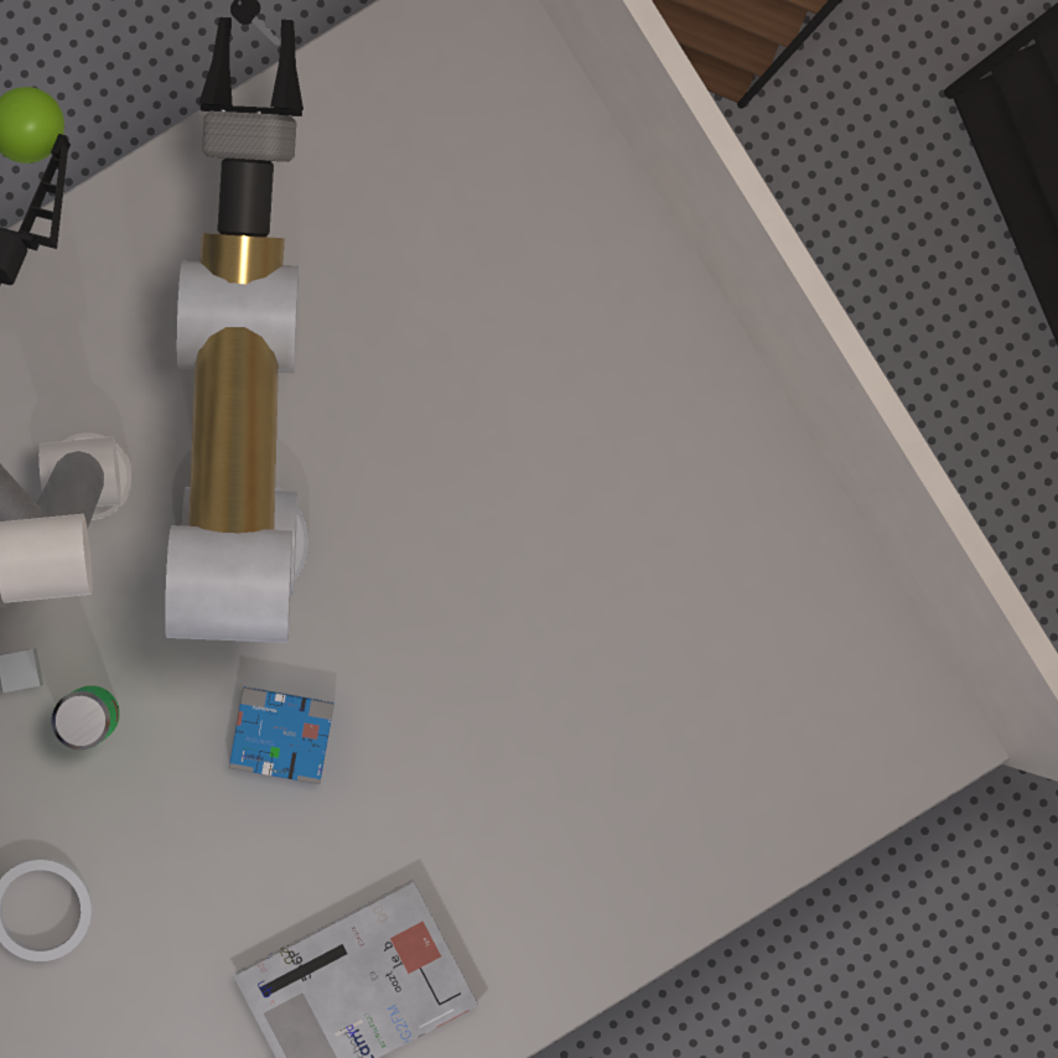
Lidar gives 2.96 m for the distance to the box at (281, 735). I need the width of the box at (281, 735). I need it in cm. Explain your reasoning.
Depth ≈ 296.0 cm (given)
Opposite edges: (237, 727), (326, 743)
Apparent size = √((326 - 237)² + (743 - 727)²) = 90 px
Focal length ≈ 3170 px
True size = depth · apparent size / focal length = 296.0 · 90 / 3170 = 8.4 cm
